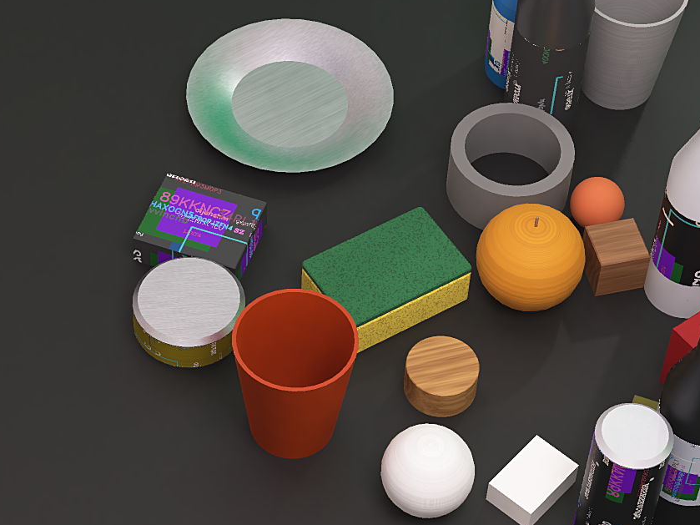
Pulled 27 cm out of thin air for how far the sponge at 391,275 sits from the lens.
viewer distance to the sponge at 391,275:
170 cm
